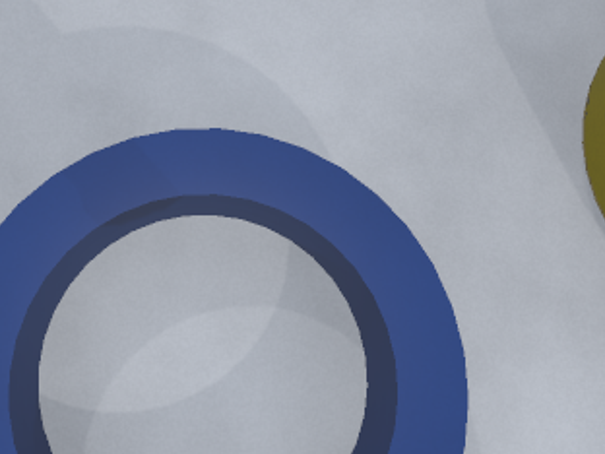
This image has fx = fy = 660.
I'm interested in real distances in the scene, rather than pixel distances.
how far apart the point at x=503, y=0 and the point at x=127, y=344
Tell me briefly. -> Looks like 129 millimetres.
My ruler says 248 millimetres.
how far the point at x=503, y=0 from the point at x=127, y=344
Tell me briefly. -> It comes to 248 millimetres.
